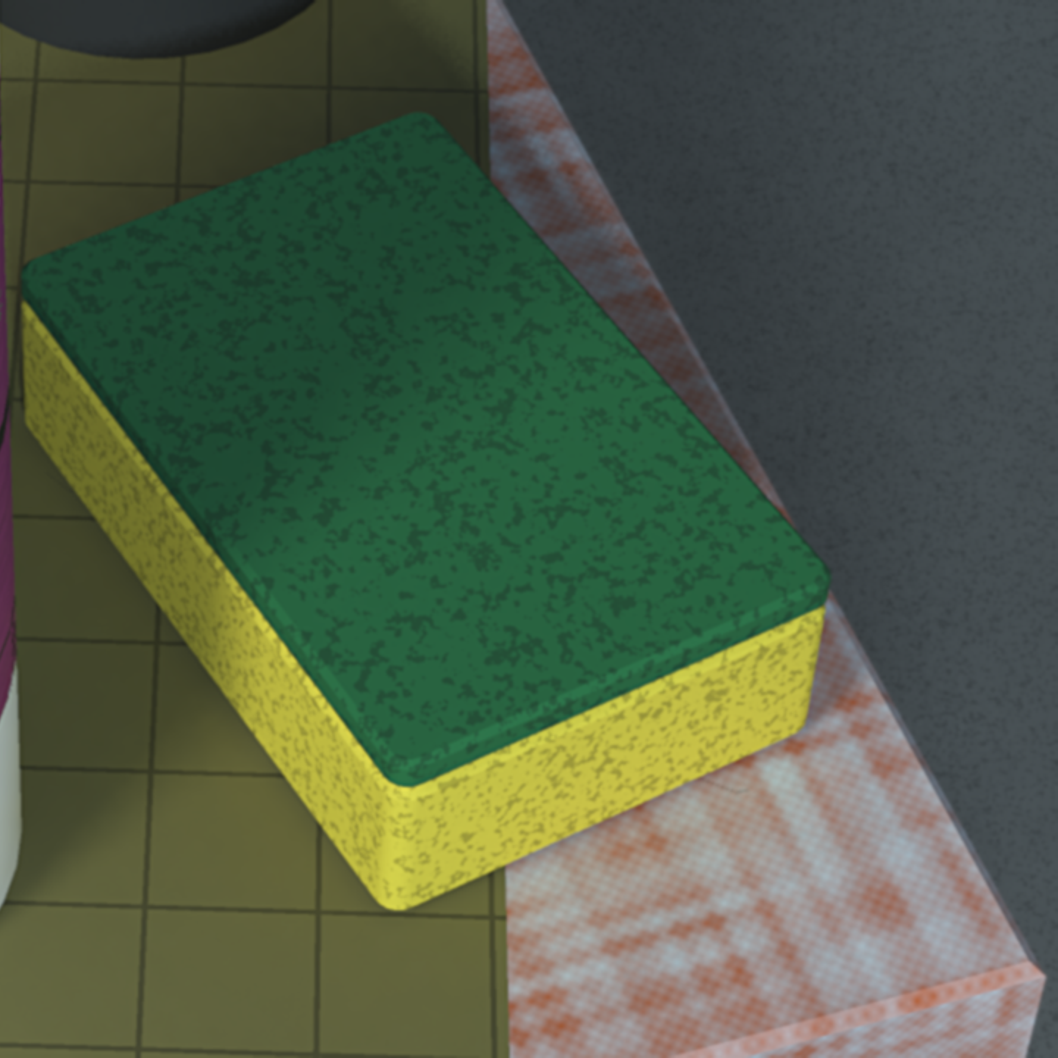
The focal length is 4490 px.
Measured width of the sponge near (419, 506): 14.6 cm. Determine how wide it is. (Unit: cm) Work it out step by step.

True span ≈ 14.6 cm (from the question)
No estimate is needed, so the answer is 14.6 cm.
